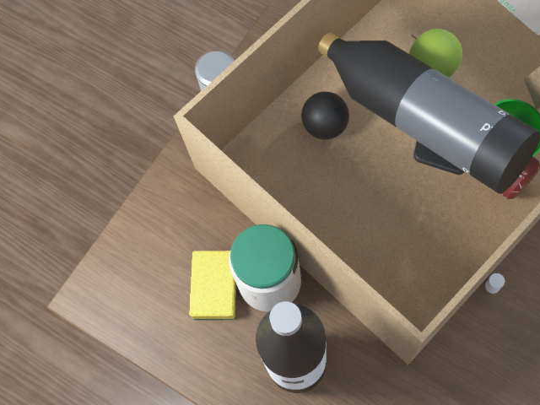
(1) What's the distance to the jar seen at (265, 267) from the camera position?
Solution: 959 millimetres.
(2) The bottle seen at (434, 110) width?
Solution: 86 millimetres.
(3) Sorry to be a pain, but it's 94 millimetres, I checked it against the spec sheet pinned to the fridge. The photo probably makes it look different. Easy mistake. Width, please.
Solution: 94 millimetres.
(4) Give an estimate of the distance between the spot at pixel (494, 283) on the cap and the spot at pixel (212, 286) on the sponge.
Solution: 403 millimetres.
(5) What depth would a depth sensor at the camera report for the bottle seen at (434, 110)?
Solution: 1075 millimetres.
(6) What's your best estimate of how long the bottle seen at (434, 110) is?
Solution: 347 millimetres.
